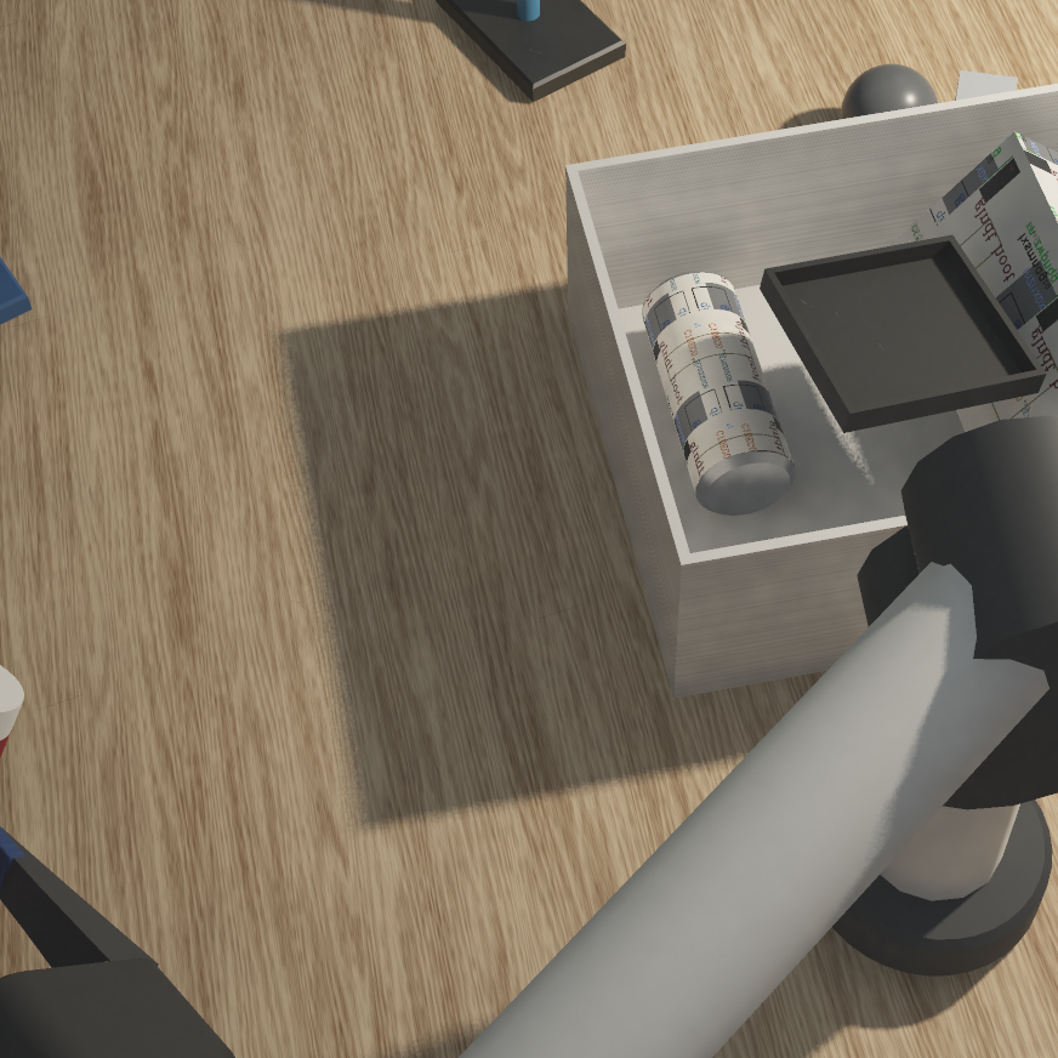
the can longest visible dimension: 13.8 cm
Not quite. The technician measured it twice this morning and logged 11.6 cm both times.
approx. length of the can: 11.6 cm
